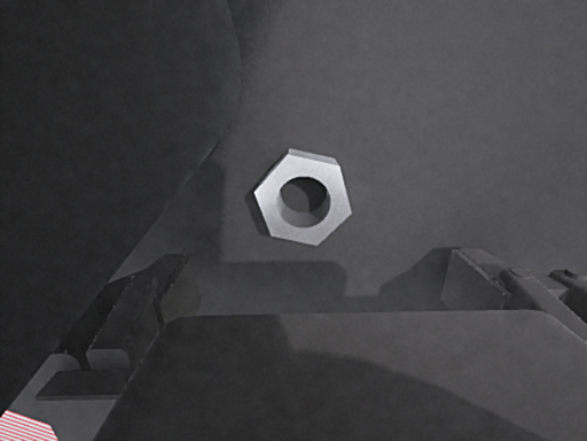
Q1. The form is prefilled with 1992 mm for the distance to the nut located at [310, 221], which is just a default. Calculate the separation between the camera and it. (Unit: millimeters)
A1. The depth is 88 mm.

